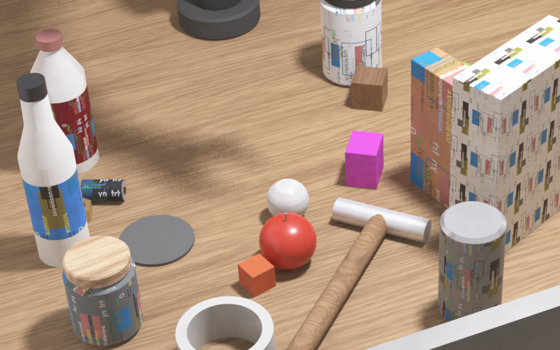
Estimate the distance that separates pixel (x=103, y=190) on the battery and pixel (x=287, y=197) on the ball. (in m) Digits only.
0.23
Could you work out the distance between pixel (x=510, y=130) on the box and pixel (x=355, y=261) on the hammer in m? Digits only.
0.22
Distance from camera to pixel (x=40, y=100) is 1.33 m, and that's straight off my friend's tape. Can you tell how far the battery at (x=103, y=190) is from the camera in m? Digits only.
1.51
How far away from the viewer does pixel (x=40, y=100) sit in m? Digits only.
1.33
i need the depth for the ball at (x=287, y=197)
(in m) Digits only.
1.45
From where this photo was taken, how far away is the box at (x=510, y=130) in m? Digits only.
1.32
